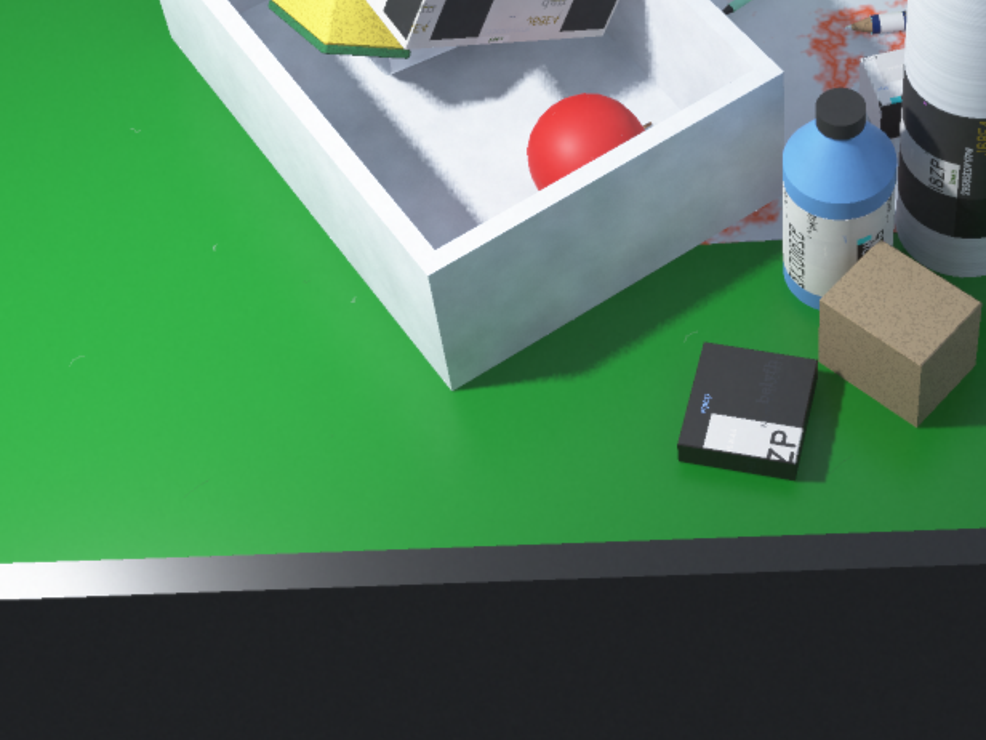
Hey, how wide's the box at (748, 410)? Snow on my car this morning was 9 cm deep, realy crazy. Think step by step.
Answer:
Distance from the camera ~ 136.3 cm
Opposite edges: (689, 400), (808, 420)
Apparent size = sqrt((808 - 689)**2 + (420 - 400)**2) = 121 px
Focal length ~ 2260 px
Actual size = distance from the camera * apparent size / focal length = 136.3 * 121 / 2260 = 7.3 cm
